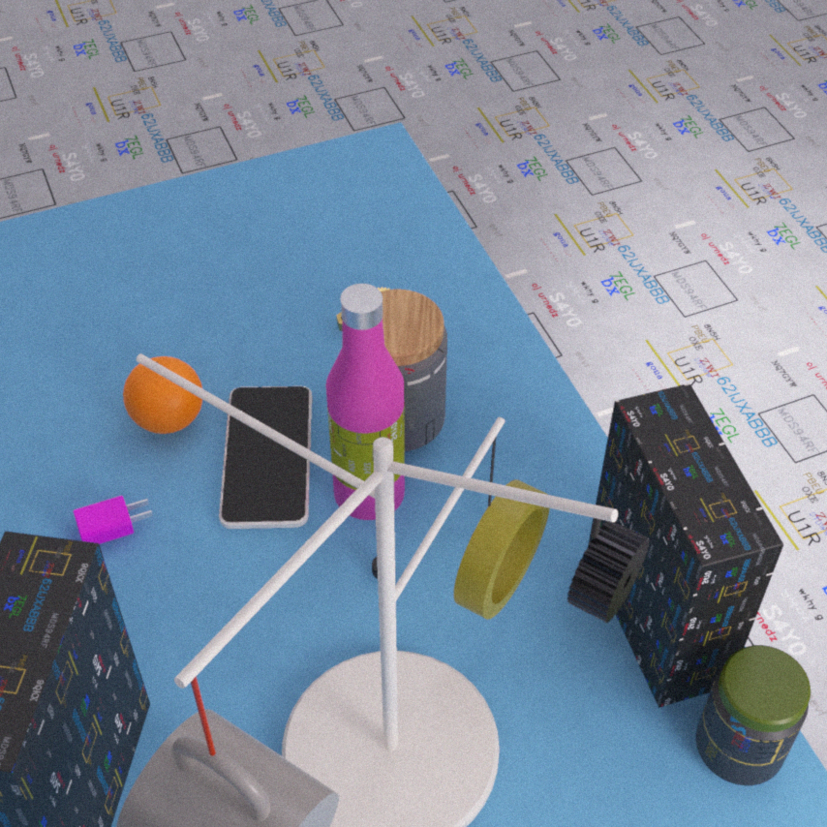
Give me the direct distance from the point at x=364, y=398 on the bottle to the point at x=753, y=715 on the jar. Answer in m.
Approximately 0.359 m.
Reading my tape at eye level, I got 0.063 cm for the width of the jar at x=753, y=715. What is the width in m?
About 0.063 m, going by the photo. Is 0.063 cm a typo?
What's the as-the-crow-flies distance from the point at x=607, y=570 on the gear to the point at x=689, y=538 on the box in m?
Straight line: 0.239 m.
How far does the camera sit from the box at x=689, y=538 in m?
That's 0.854 m.
